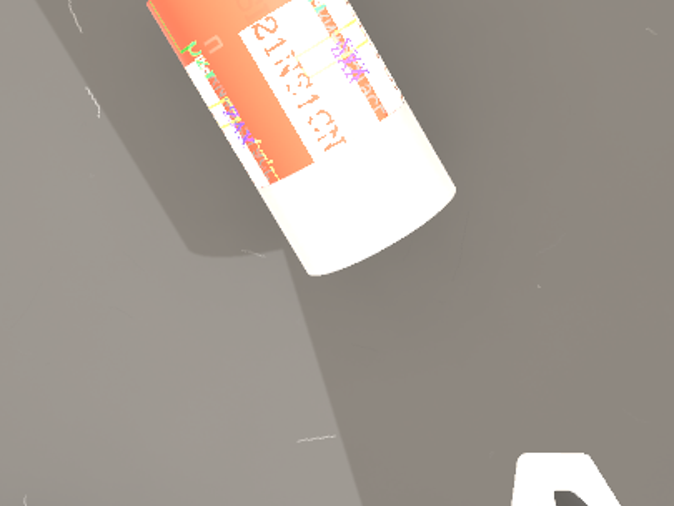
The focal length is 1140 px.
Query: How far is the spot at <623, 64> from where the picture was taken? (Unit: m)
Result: 0.234
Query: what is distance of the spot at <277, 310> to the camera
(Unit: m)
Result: 0.245
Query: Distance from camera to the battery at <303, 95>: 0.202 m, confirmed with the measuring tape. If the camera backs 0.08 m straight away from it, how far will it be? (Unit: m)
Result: 0.282
